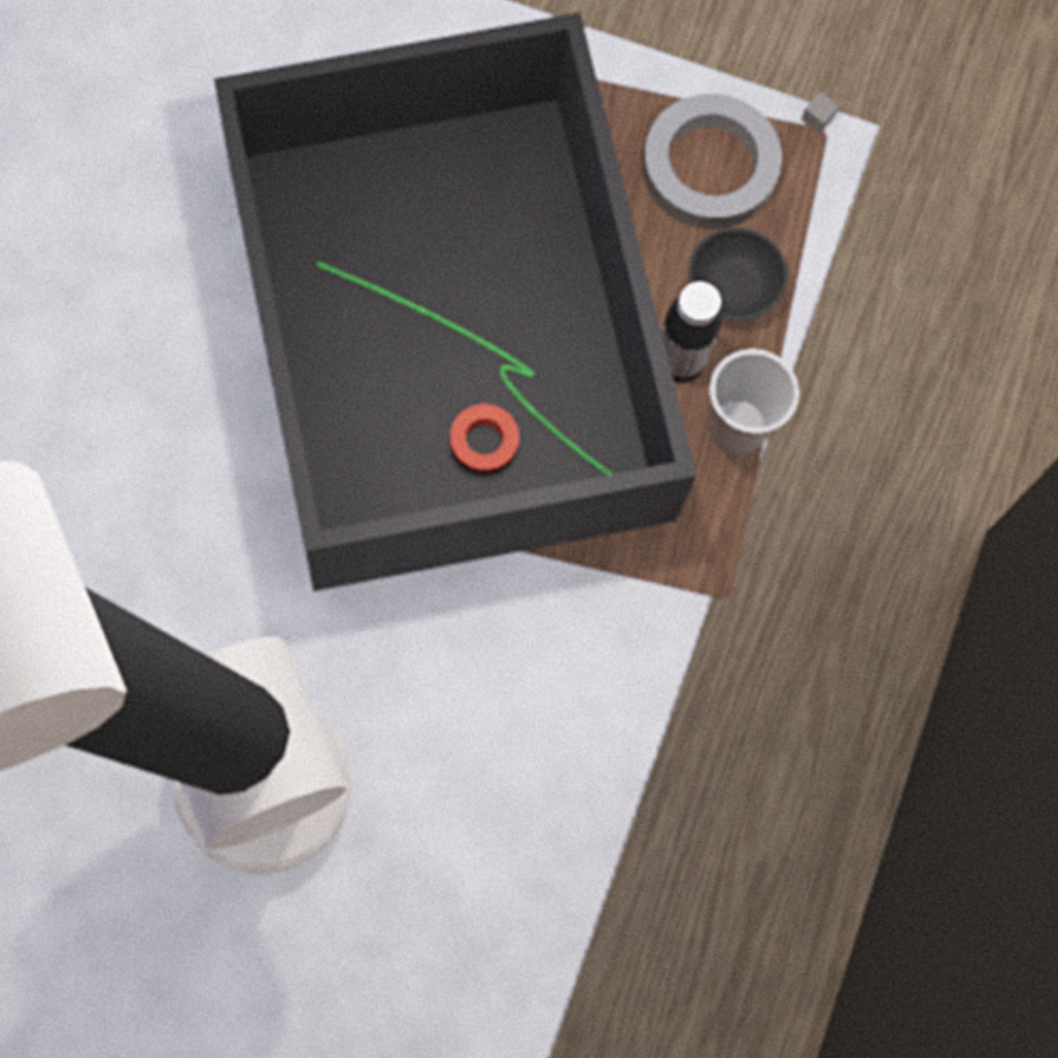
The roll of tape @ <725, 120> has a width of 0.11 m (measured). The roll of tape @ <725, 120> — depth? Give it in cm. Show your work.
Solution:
Physical size ~ 11.0 cm (given)
Endpoints: (649, 140), (774, 182)
Size in pixels = sqrt((774 - 649)**2 + (182 - 140)**2) = 132 px
Focal length ~ 2040 px
Depth = focal length * physical size / size in pixels = 2040 * 11.0 / 132 = 170.0 cm
